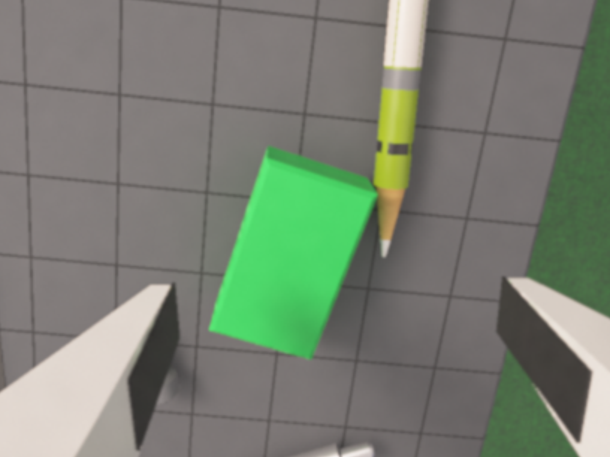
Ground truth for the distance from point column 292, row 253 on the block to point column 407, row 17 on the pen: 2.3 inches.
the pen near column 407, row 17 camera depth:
4.2 inches
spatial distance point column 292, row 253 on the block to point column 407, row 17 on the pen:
2.3 inches
